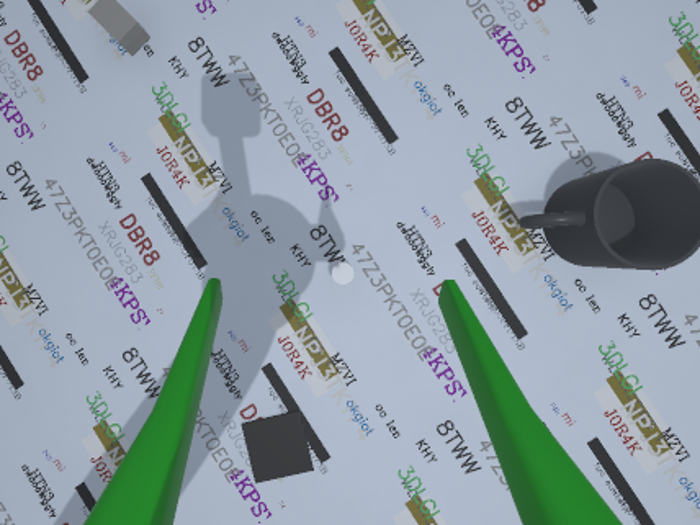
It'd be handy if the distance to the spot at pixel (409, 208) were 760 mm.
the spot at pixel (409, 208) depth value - 393 mm
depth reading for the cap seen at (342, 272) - 370 mm
